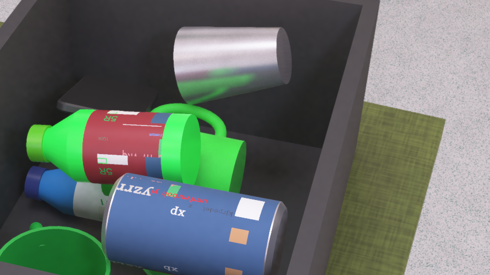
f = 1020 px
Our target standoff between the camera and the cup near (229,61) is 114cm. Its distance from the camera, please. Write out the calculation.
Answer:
Physical size ≈ 5.8 cm
Opposite edges: (232, 27), (232, 95)
Size in the image = 95 − 27 = 68 px
Distance from the camera = focal length × physical size / size in the image = 1020 × 5.8 / 68 = 87.0 cm
